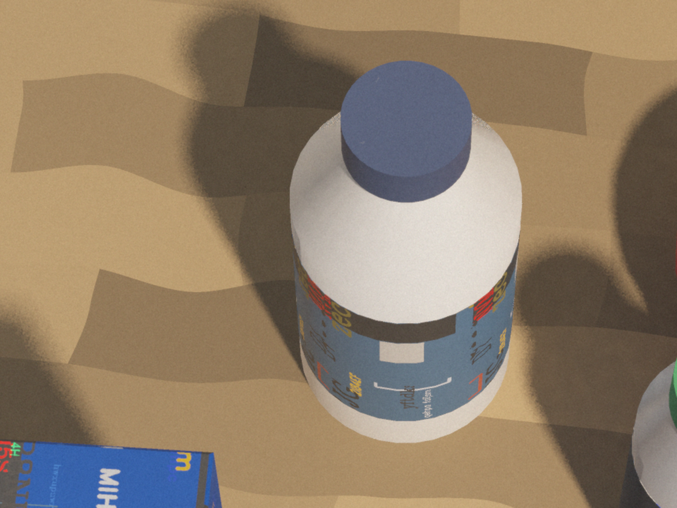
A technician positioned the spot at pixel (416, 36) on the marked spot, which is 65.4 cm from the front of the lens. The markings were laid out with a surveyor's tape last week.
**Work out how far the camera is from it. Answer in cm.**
65.4 cm.

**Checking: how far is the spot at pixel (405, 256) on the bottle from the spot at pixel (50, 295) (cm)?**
11.4 cm.

